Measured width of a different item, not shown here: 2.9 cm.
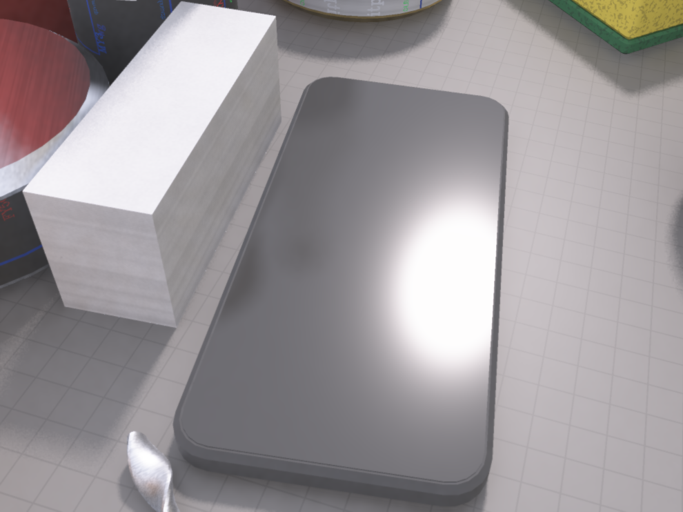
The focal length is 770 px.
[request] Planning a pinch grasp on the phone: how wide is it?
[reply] The phone has a width of 6.8 cm.
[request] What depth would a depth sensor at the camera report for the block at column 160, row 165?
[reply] The depth of the block at column 160, row 165 is 17.5 cm.
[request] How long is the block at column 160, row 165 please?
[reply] The overall length of the block at column 160, row 165 works out to 9.5 cm.
